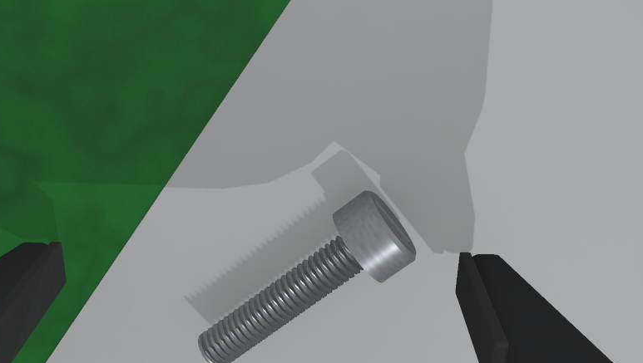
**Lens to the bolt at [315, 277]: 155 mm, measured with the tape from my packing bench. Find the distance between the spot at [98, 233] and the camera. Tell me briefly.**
167 mm from the camera.

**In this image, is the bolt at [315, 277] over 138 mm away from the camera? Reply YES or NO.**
YES

